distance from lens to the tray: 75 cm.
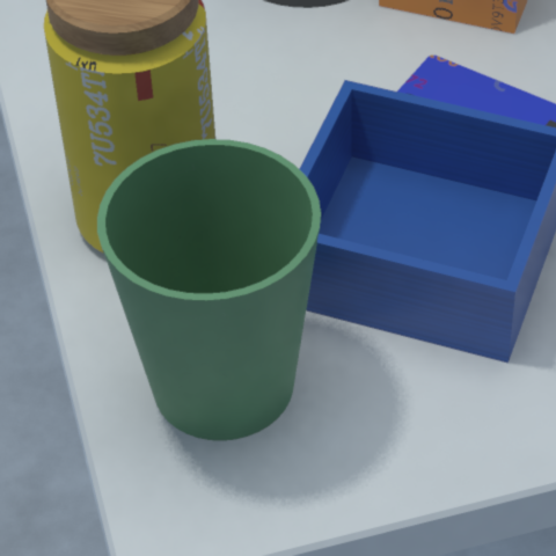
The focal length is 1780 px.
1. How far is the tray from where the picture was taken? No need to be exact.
75 cm
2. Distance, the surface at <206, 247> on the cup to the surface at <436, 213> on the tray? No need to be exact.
12 cm
